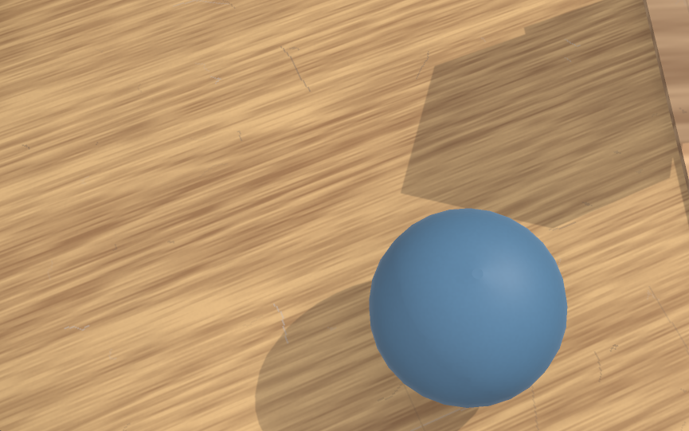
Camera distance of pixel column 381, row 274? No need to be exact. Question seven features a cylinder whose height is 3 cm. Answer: Around 19 cm
